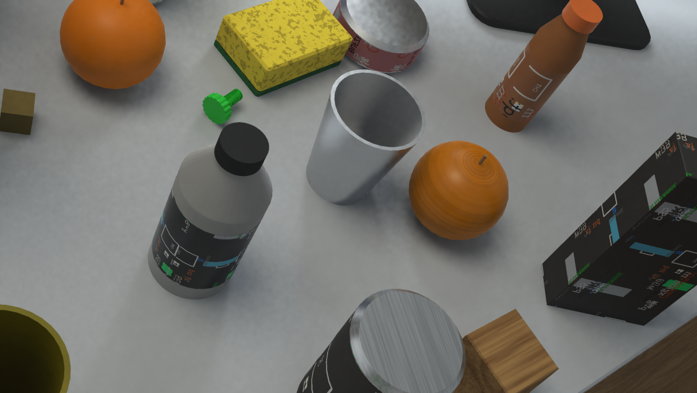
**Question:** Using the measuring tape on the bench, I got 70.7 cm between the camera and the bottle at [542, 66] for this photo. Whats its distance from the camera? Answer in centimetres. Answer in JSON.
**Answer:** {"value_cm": 70.7}

